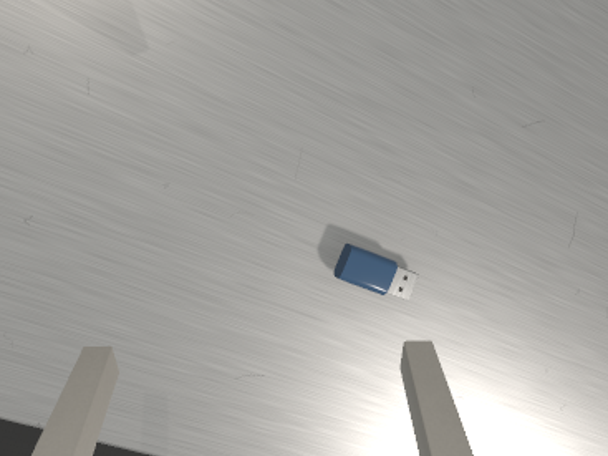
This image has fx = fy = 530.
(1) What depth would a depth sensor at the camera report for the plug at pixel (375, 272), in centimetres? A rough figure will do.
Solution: 22 centimeters
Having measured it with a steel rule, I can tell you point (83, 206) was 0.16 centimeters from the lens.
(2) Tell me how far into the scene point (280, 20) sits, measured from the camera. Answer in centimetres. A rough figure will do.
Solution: 20 centimeters
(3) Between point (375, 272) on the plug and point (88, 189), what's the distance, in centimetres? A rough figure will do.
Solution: 12 centimeters
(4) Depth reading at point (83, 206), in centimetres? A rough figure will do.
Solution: 0.16 centimeters can't be right. It looks like about 19 centimeters.
